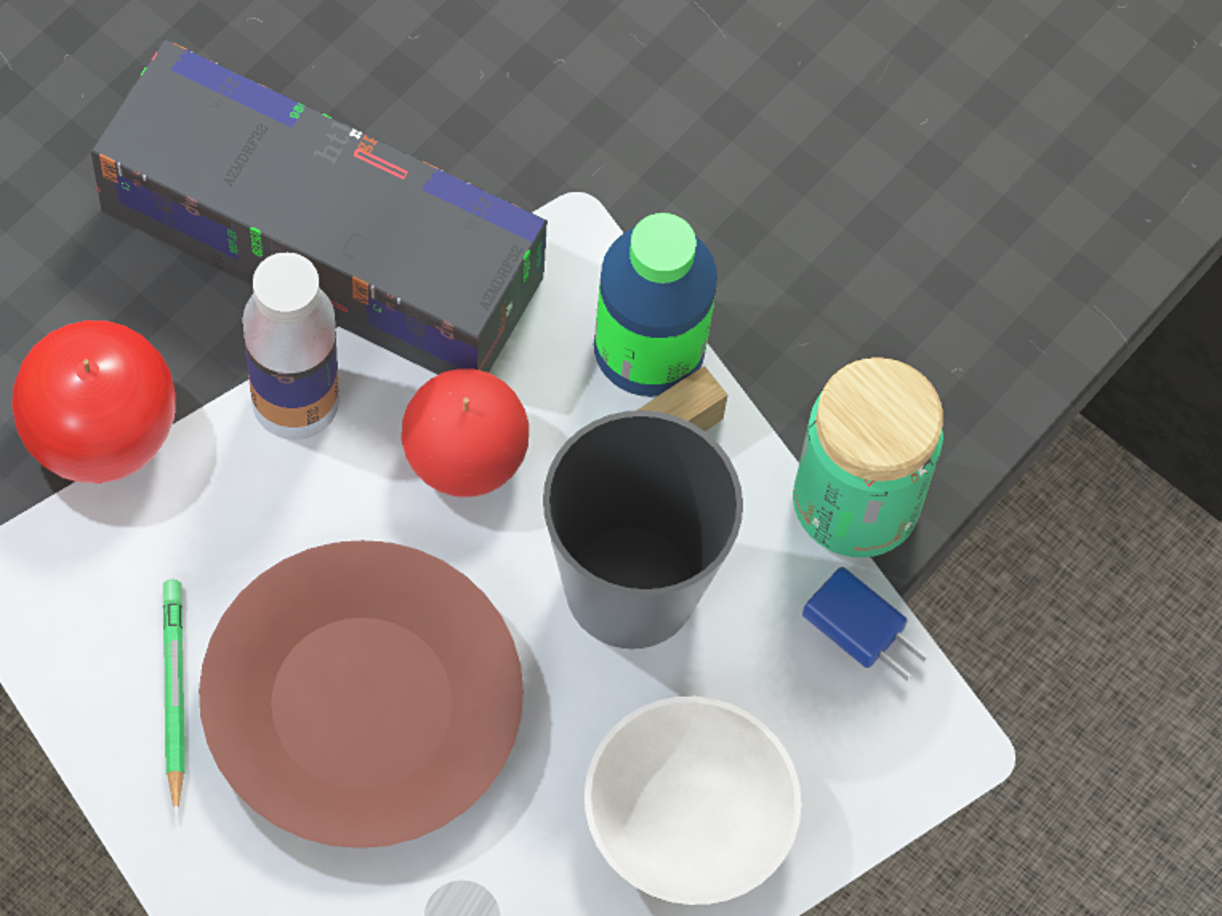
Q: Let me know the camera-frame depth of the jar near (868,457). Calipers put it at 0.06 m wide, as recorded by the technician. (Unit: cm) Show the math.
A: Real span ≈ 6.0 cm (from the question)
Opposite edges: (806, 437), (931, 478)
Span in the image = √((931 − 806)² + (478 − 437)²) = 132 px
Focal length ≈ 3560 px
Depth = focal length × real span / span in the image = 3560 × 6.0 / 132 = 161.8 cm
